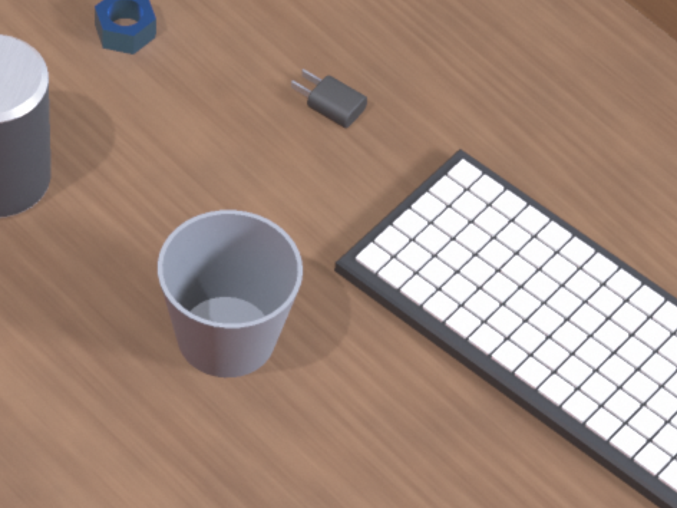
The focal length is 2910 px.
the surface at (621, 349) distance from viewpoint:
1.9 m
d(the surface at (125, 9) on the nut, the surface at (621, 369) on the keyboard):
0.4 m
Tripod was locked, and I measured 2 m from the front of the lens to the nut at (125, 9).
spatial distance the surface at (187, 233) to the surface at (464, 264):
0.2 m
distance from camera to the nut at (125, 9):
2 m
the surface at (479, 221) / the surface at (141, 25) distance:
0.3 m
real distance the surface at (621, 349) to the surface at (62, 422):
0.4 m
